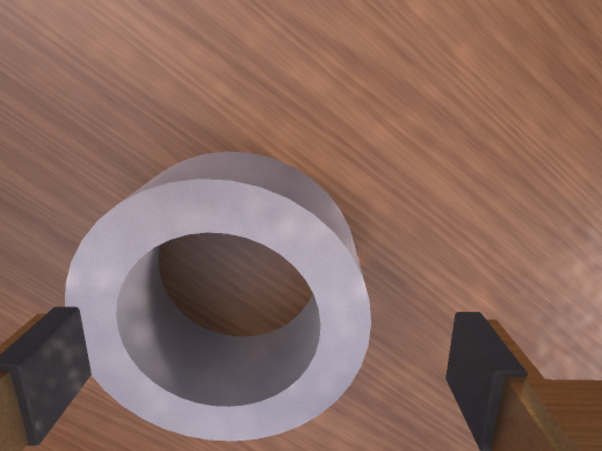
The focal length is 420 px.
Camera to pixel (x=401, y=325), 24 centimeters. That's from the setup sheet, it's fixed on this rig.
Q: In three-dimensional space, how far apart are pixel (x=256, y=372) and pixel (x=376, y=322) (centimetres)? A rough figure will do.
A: roughly 7 centimeters
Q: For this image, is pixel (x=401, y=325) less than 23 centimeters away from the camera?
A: nope
